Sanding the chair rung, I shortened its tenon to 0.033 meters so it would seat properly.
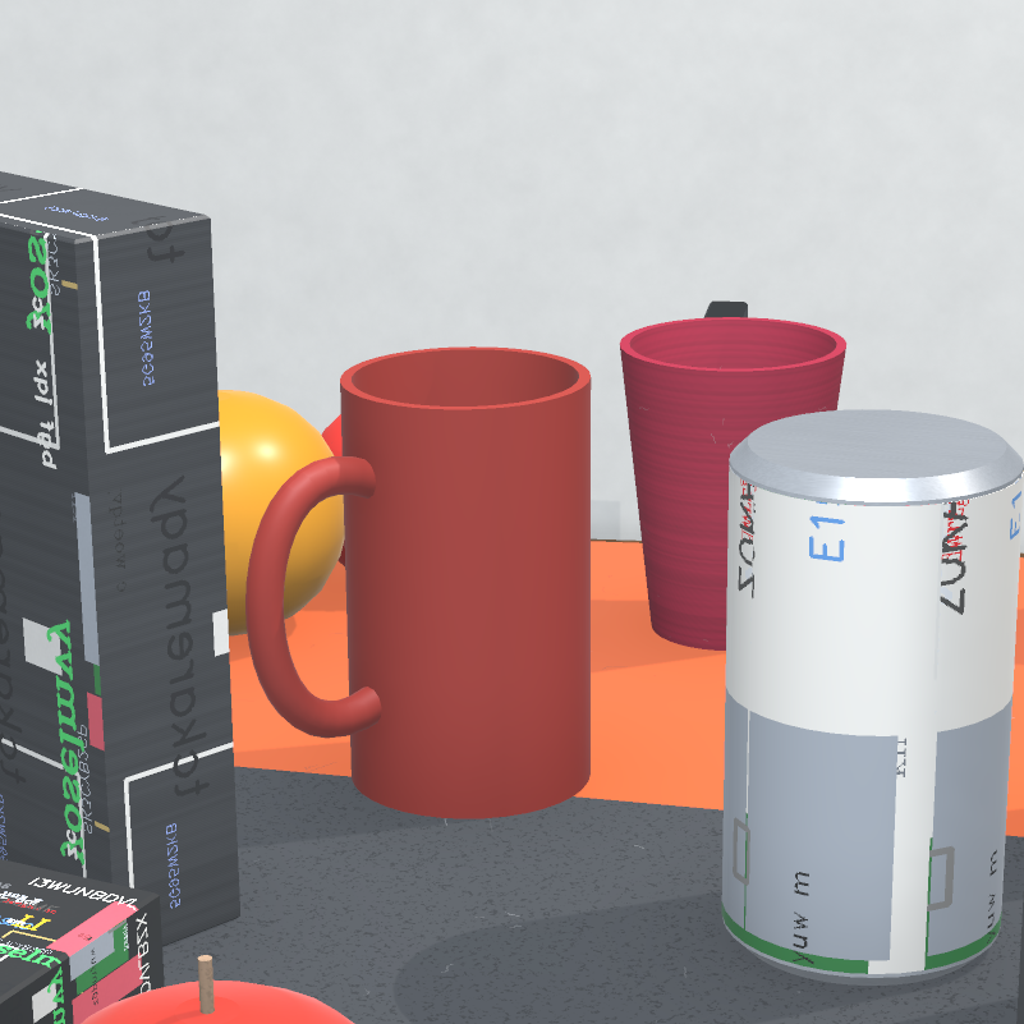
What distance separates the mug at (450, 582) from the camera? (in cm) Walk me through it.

Physical span ≈ 9.3 cm
Edges: (247, 582), (589, 582)
Span in the image = 589 - 247 = 342 px
Focal length ≈ 2950 px
Distance = focal length · physical span / span in the image = 2950 · 9.3 / 342 = 80.2 cm
